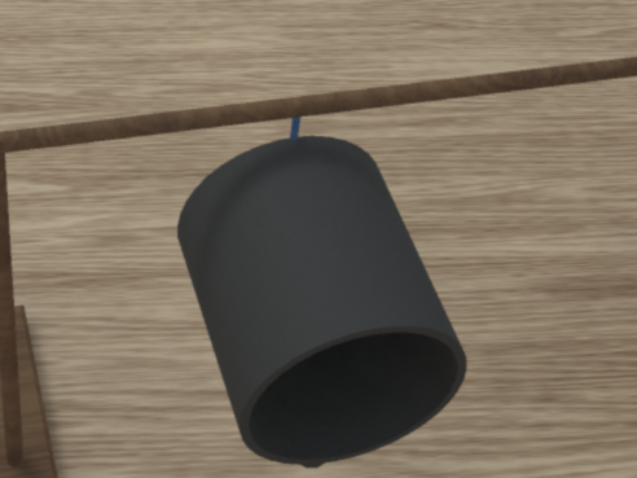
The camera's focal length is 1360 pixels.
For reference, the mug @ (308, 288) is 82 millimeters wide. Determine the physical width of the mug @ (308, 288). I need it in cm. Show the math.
Actual size = 8.2 cm (as stated)
There's nothing to calculate: the width is 8.2 cm.
